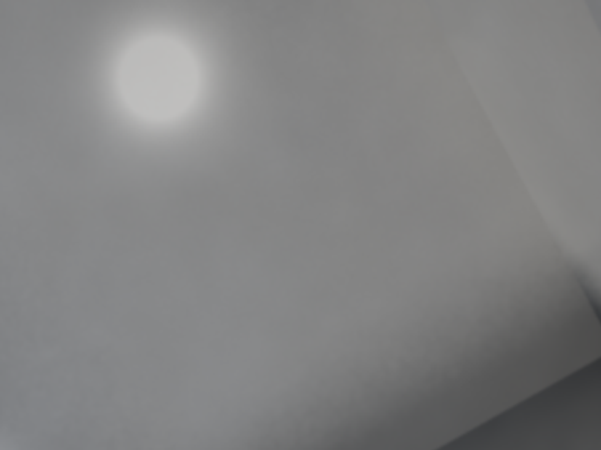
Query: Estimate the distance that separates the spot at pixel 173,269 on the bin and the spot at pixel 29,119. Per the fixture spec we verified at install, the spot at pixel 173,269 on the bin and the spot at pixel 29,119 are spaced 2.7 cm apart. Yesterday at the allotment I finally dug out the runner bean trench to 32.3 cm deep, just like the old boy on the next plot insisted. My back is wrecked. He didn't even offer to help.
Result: 2.7 cm
